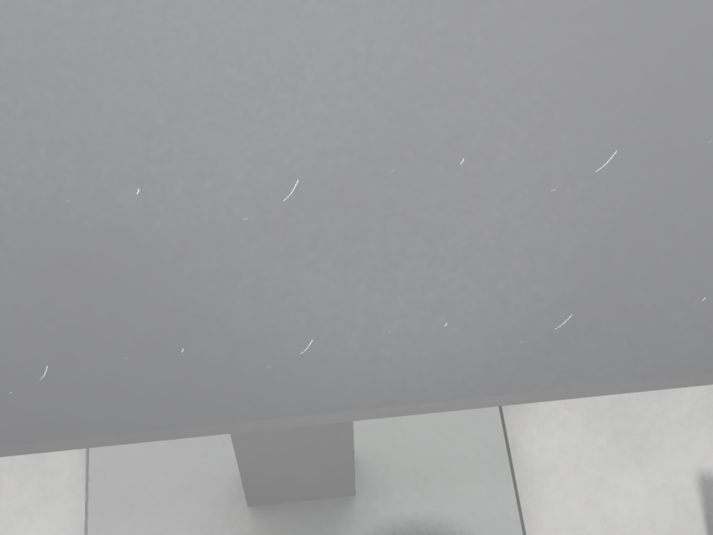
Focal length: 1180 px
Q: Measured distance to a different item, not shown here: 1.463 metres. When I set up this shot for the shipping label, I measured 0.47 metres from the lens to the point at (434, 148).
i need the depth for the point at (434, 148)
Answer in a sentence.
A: Relative to the camera, the point at (434, 148) sits at a depth of 0.47 metres.
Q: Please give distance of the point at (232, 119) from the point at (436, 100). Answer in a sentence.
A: The point at (232, 119) and the point at (436, 100) are 0.077 metres apart.
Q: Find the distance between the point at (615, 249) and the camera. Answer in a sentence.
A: The point at (615, 249) sits 0.547 metres from the camera.
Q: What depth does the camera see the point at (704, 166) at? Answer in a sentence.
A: The distance between the lens and the point at (704, 166) is 0.499 metres.
